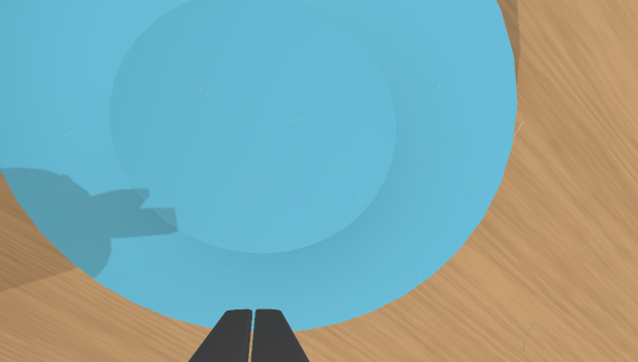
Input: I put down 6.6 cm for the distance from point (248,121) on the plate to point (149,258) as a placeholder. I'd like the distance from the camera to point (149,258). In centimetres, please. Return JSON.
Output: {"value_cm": 22.7}
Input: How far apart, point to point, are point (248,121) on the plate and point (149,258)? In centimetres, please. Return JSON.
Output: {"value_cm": 8.6}
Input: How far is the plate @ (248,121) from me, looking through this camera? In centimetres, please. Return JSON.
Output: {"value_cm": 19.9}
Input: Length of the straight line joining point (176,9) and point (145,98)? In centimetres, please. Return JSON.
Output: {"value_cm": 3.9}
